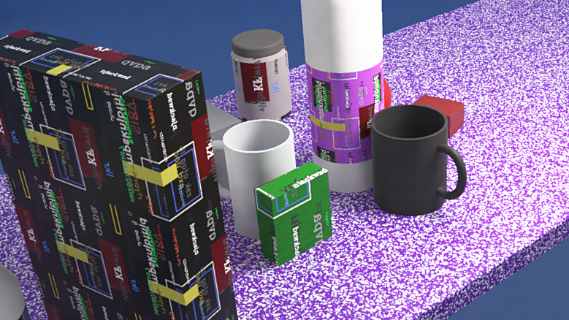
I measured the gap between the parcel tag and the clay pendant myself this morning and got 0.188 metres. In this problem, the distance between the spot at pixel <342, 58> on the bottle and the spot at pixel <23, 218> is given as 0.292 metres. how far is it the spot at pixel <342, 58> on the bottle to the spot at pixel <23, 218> 0.292 metres
